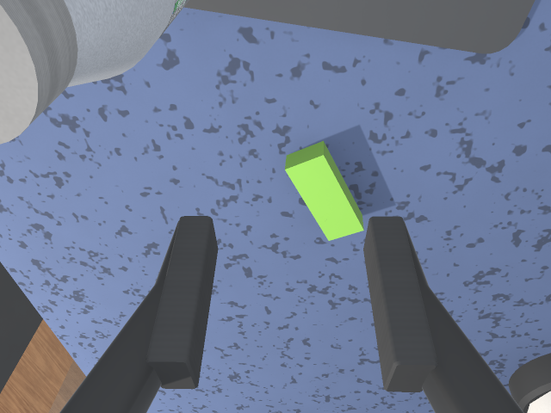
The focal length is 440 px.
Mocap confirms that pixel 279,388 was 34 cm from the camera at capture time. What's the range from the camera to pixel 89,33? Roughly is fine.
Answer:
about 7 cm
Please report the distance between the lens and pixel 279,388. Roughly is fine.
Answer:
34 cm
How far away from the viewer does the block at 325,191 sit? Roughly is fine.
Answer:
about 19 cm
